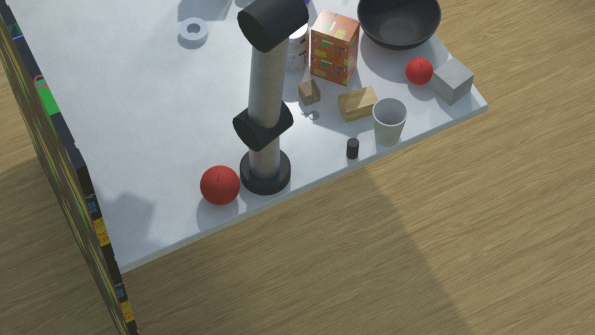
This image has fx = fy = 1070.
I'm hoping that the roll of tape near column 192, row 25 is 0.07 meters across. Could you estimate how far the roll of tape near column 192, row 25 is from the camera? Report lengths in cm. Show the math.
Real size ≈ 6.6 cm
Opposite edges: (179, 33), (208, 29)
Size in pixels = √((208 − 179)² + (33 − 29)²) = 29 px
Distance from the camera = focal length × real size ÷ size in pixels = 1070 × 6.6 ÷ 29 = 243.5 cm
